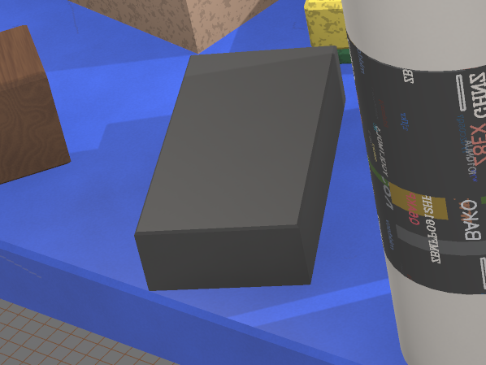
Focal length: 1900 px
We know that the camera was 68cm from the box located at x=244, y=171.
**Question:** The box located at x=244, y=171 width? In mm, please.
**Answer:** 63

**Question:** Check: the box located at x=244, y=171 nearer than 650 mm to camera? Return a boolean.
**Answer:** false

